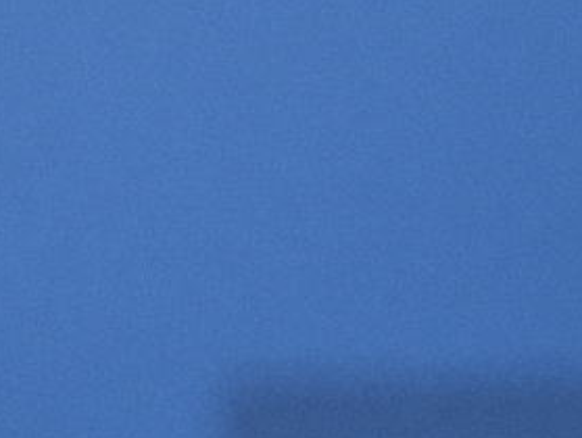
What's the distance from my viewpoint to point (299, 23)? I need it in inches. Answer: 3.4 in.
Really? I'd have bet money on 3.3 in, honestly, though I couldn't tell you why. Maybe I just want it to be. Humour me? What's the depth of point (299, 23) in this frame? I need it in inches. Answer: 3.4 in.
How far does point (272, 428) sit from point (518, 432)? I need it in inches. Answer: 0.9 in.
